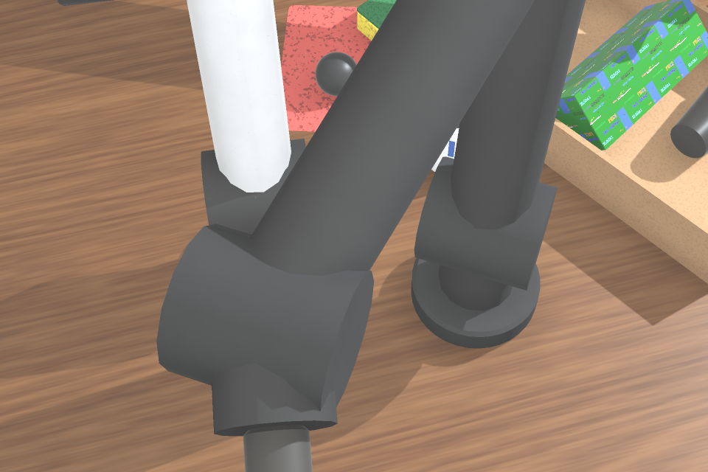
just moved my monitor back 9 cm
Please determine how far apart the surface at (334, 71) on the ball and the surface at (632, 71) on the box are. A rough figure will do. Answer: 34 cm
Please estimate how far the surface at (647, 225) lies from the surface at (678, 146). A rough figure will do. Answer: 12 cm
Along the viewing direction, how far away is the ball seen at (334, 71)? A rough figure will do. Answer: 122 cm
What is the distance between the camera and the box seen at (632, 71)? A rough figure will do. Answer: 117 cm
